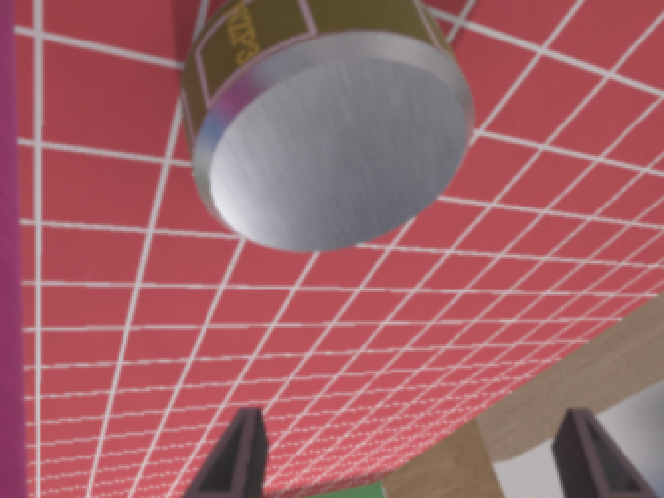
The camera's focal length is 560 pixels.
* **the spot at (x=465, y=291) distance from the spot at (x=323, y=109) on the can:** 8 in
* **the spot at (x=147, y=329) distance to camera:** 11 in
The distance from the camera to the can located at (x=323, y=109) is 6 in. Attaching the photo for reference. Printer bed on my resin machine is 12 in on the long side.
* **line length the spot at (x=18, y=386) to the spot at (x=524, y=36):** 7 in
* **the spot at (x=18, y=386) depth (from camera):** 3 in
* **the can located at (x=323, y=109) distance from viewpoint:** 6 in
